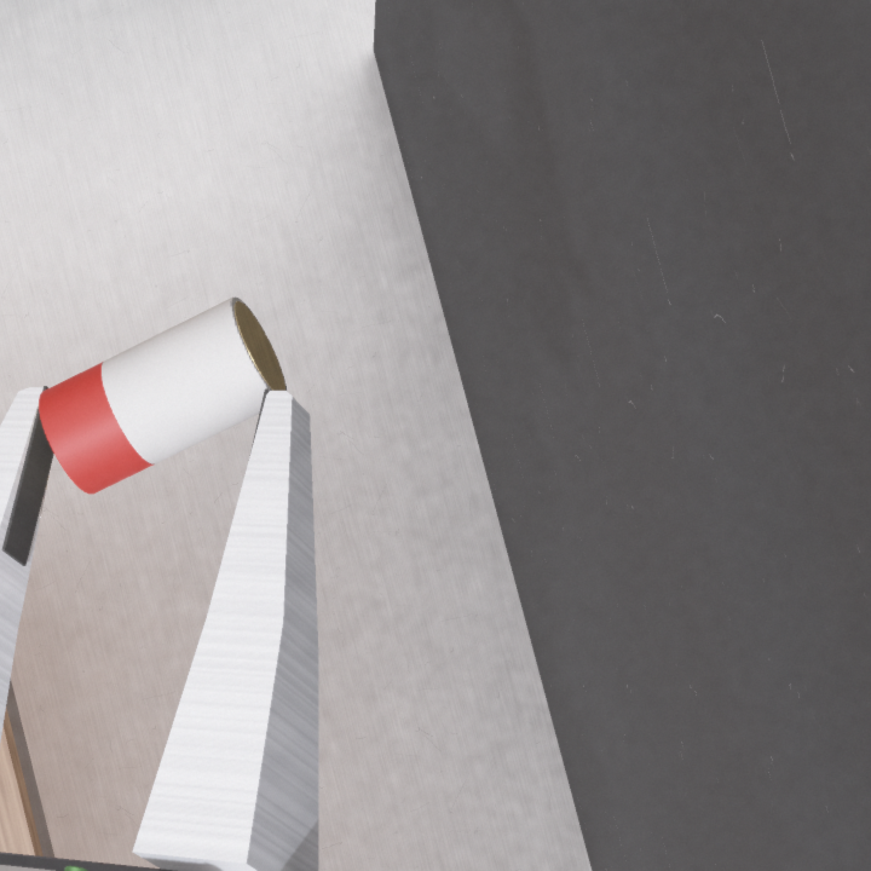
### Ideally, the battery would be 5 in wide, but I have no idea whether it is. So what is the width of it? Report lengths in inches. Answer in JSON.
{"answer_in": 1}

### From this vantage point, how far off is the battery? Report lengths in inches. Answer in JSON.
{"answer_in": 22.5}

